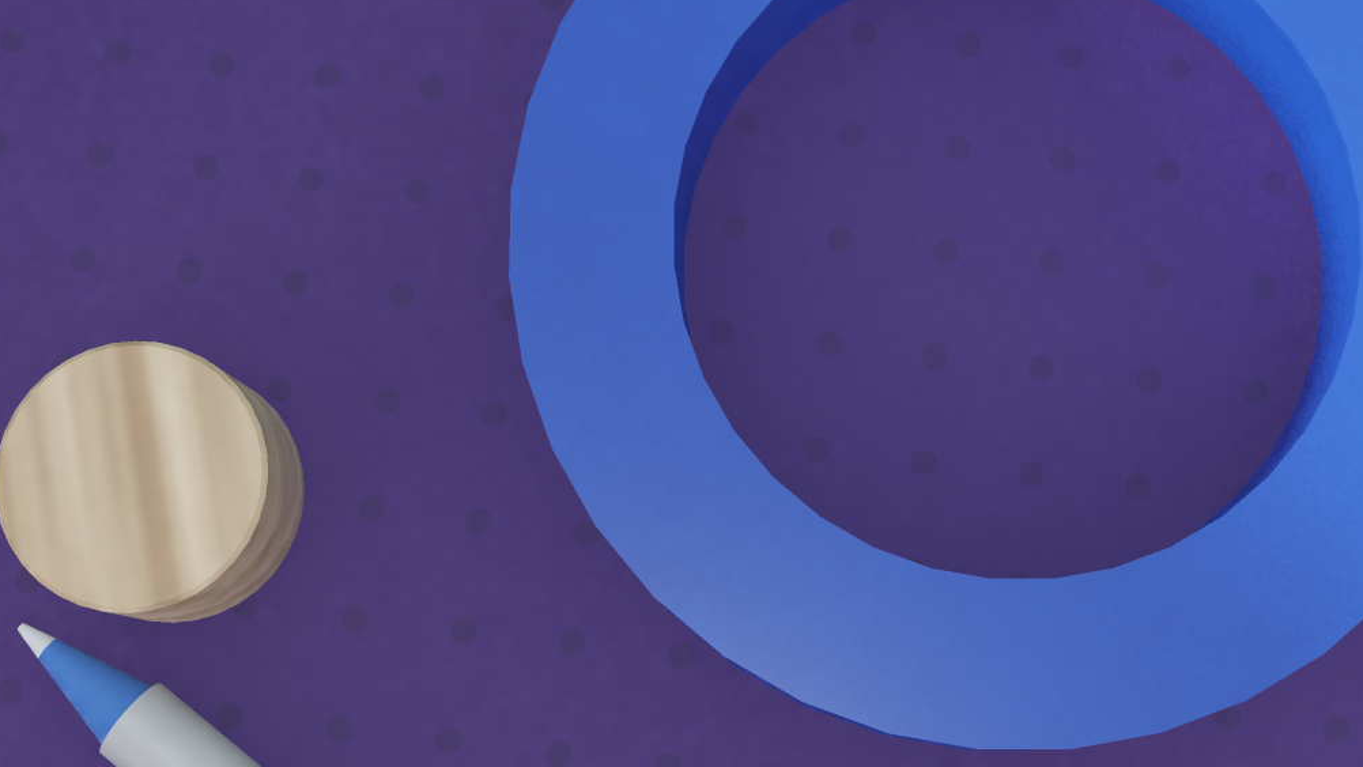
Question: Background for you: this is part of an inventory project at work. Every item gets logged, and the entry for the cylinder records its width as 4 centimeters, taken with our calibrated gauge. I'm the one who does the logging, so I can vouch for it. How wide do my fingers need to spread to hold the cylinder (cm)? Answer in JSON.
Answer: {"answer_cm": 4}

